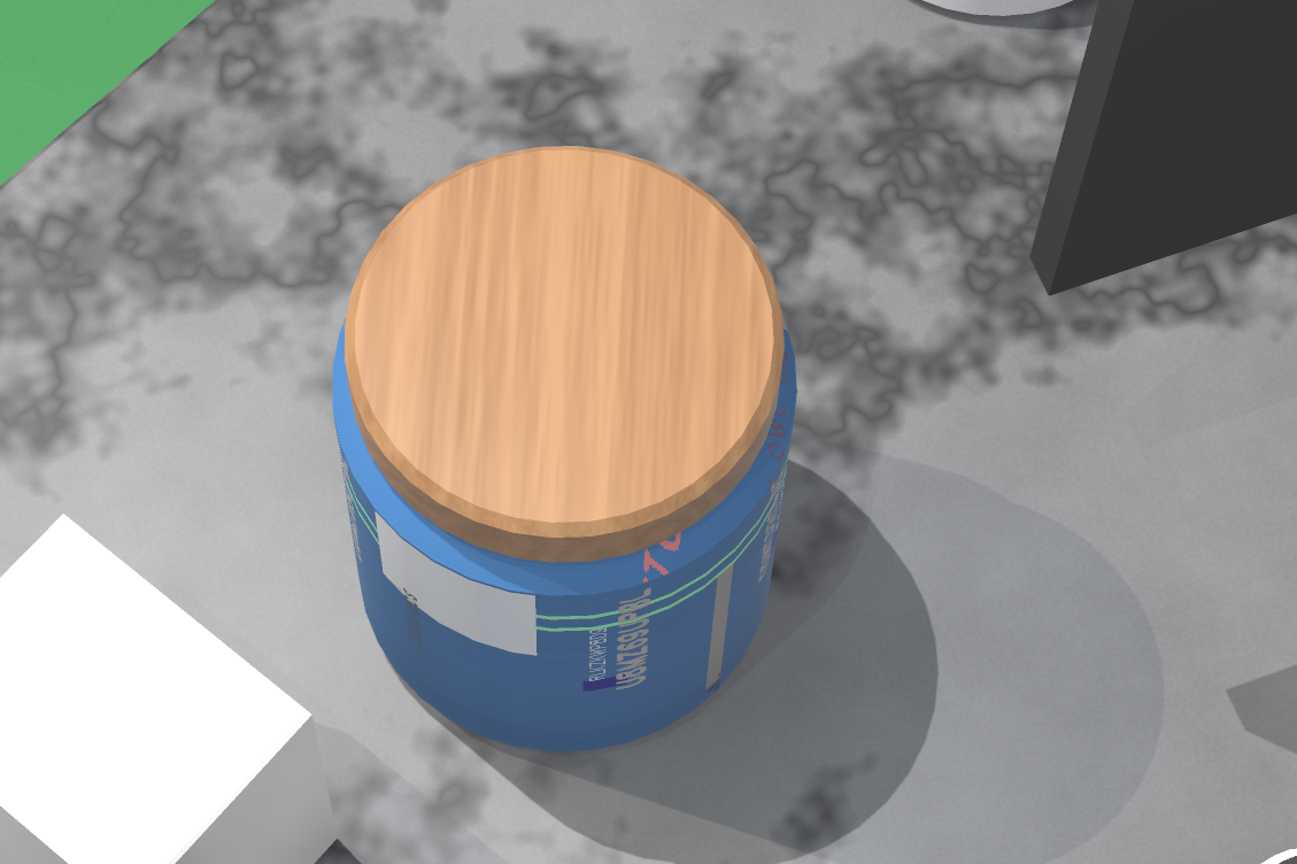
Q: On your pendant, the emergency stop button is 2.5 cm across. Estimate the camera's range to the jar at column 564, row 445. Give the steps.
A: Real size ≈ 8.3 cm
Edges: (335, 415), (784, 479)
Size in the image = √((784 − 335)² + (479 − 415)²) = 454 px
Focal length ≈ 3190 px
Distance = focal length × real size / size in the image = 3190 × 8.3 / 454 = 58.3 cm
